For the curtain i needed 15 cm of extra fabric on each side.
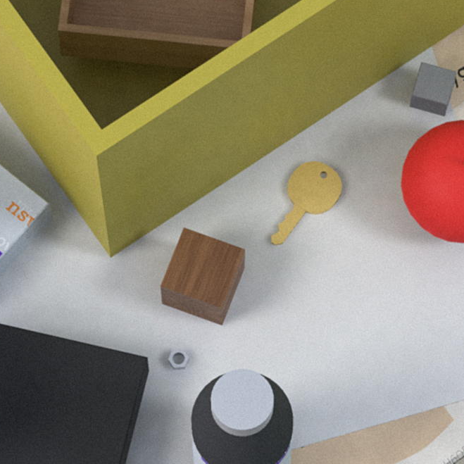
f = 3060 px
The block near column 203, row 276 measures 4 cm across.
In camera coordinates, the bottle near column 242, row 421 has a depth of 146 cm.
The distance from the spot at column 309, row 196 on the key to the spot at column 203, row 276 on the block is 8 cm.
